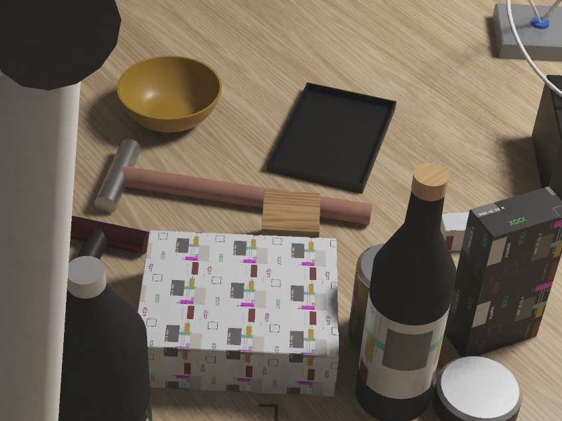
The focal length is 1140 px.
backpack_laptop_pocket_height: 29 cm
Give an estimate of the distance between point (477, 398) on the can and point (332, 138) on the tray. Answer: around 45.3 cm
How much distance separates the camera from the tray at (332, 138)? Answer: around 147 cm
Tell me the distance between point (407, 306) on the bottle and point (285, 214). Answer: around 27.7 cm
